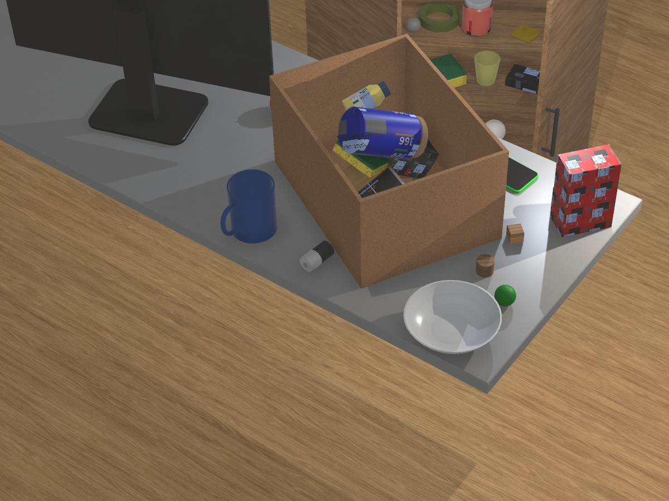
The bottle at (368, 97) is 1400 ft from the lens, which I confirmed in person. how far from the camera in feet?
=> That 1400 ft doesn't fit this picture. I'd estimate 9 ft.
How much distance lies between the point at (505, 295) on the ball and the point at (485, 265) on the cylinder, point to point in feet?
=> 0.3 ft.
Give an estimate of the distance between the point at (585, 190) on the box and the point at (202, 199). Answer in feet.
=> 2.5 ft.
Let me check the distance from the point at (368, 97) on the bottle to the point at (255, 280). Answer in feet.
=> 3.8 ft.
